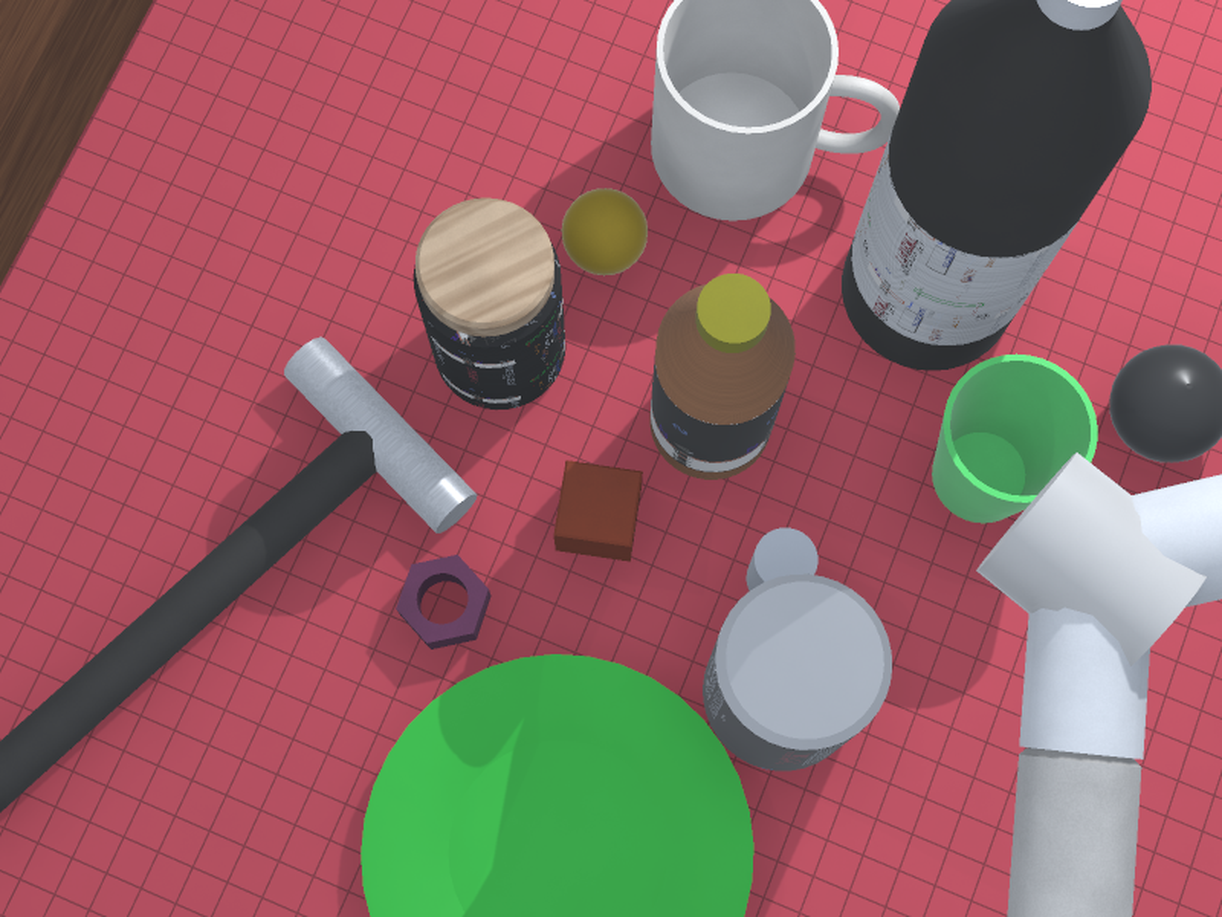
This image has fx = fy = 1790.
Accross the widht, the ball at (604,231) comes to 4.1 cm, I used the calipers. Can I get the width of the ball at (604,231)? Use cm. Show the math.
Physical span ≈ 4.1 cm (as stated)
Answer: 4.1 cm
